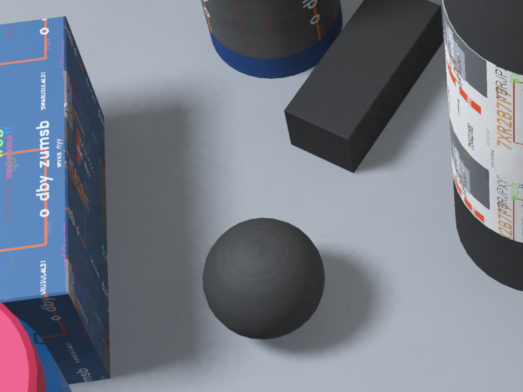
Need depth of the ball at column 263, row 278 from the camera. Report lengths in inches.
24 in
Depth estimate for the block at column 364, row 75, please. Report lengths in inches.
26.8 in
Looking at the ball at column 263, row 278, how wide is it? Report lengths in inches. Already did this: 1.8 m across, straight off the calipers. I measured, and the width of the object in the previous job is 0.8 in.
It looks closer to 1.8 in, so I'd double-check that 1.8 m.
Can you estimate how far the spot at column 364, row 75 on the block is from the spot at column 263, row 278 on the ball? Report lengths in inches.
4.4 in
